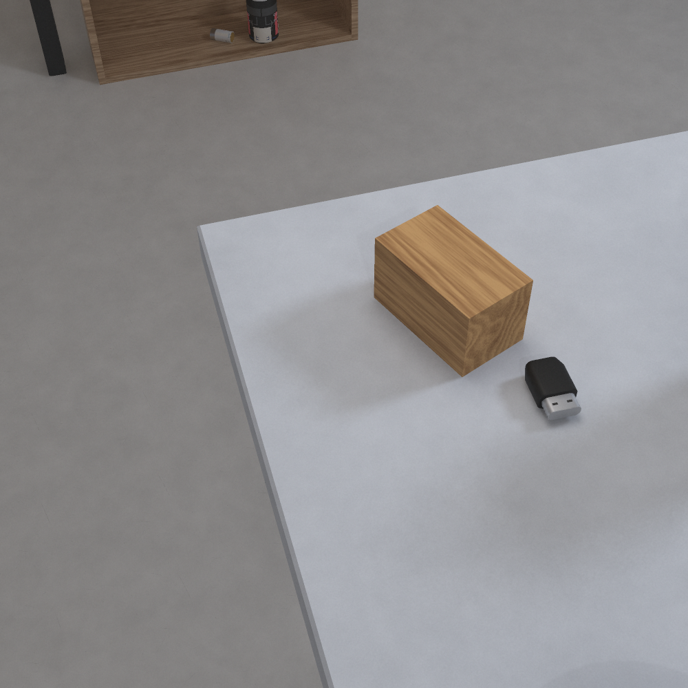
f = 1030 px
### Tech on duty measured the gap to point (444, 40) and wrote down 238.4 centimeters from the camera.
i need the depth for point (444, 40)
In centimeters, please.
238.4 centimeters

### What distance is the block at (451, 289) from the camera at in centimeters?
53 centimeters

